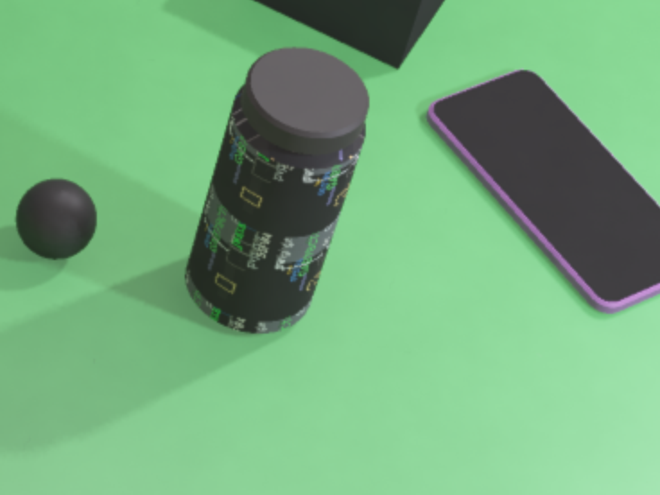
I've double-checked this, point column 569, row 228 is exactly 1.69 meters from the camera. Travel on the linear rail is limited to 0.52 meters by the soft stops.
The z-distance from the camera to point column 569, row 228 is 1.69 meters.
